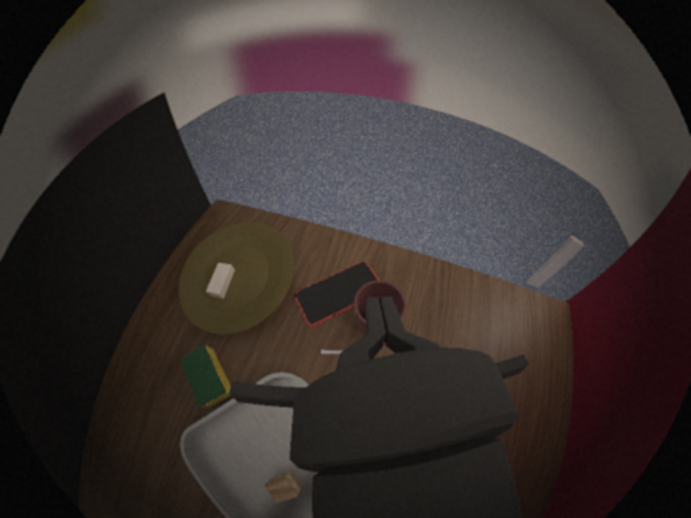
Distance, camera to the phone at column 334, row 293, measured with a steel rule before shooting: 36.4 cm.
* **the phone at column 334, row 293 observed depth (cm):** 36.4
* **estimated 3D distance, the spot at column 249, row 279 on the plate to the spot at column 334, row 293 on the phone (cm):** 15.5
